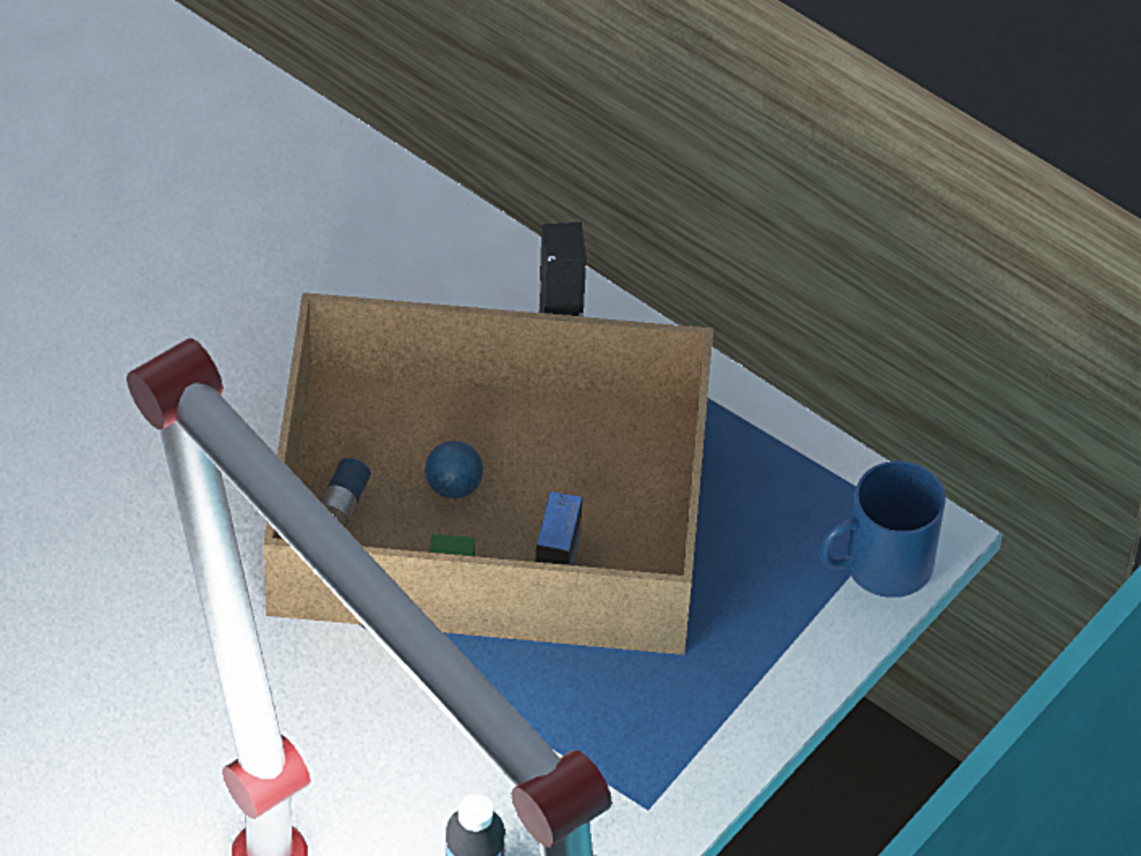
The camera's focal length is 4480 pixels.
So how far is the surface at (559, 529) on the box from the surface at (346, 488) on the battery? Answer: About 0.2 m.
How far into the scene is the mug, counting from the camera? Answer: About 4.3 m.
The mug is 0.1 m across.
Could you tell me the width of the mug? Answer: 0.1 m.
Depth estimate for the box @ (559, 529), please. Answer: About 4.5 m.
